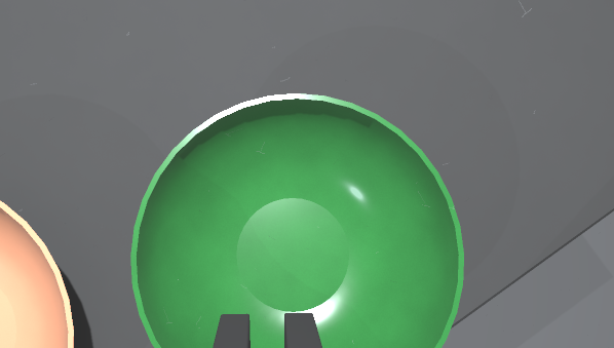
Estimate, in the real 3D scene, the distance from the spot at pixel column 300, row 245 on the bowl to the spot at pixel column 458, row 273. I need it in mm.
101 mm.
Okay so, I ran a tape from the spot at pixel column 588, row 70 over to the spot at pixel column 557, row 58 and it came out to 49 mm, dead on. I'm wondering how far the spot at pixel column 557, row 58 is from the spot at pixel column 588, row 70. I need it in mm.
49 mm.
